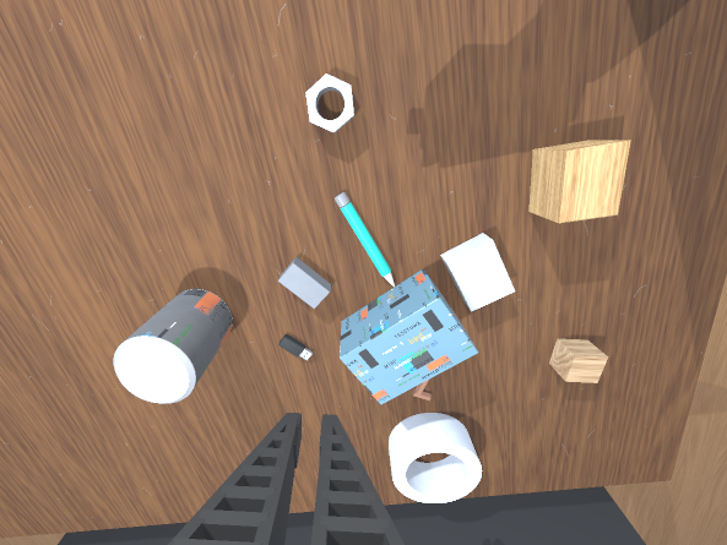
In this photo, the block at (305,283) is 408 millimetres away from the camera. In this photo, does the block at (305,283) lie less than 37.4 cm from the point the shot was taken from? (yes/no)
No.
